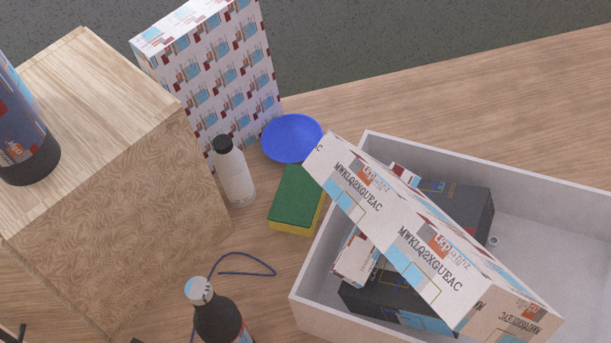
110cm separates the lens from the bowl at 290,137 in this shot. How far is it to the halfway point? 55cm
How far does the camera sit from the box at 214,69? 92.7cm
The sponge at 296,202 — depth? 98.3cm
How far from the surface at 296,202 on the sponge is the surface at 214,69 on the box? 24.7cm
